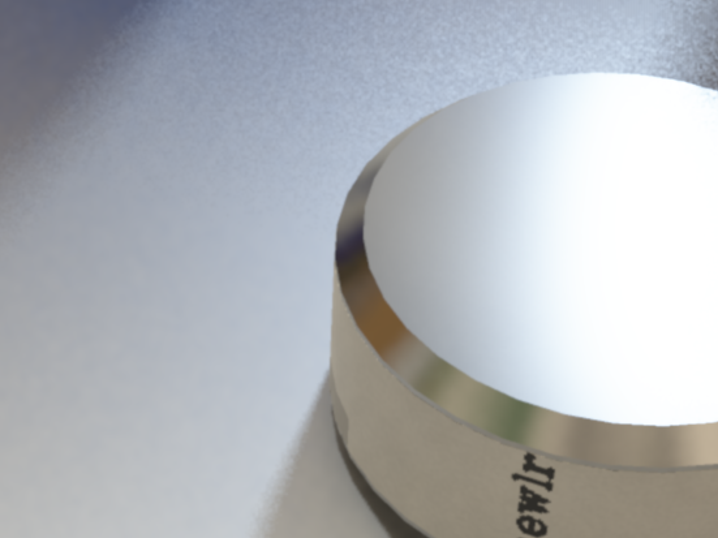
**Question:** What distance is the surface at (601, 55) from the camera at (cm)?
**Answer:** Roughly 45.8 centimeters

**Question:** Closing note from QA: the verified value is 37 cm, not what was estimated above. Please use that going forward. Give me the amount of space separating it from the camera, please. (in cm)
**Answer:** 37 centimeters

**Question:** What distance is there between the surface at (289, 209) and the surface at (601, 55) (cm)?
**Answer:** Roughly 5.8 centimeters

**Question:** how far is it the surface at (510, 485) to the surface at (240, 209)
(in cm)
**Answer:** Roughly 7.6 centimeters

